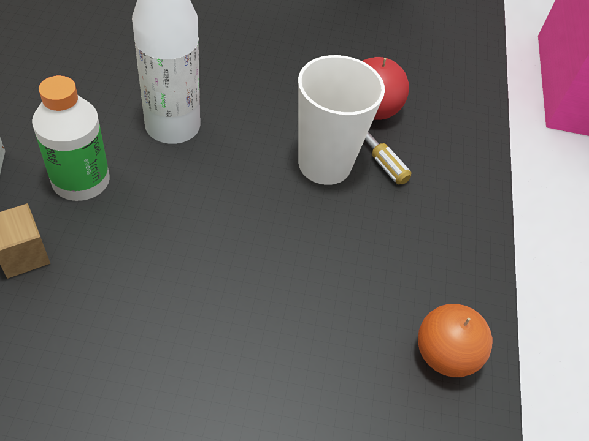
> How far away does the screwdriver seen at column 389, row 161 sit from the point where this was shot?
0.687 meters.
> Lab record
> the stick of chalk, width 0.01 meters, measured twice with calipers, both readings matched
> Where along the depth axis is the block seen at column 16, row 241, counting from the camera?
0.553 meters.
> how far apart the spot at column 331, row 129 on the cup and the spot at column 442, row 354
0.226 meters.
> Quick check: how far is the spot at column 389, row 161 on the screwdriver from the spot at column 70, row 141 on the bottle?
0.319 meters.
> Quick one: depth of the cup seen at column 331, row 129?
0.605 meters.
